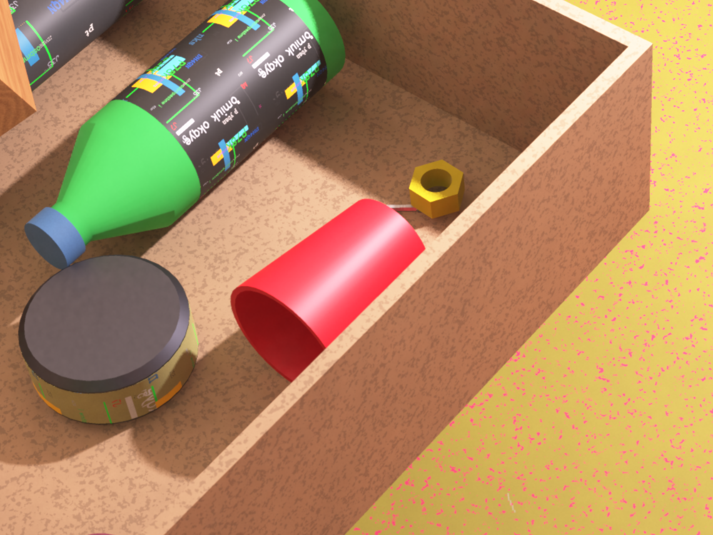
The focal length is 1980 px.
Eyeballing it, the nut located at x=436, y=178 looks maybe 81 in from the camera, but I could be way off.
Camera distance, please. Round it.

Maybe 41 in.

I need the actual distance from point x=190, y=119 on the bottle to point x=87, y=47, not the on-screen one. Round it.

I'd say 6 in.

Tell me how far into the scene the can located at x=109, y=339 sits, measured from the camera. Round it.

It's about 38 in away.

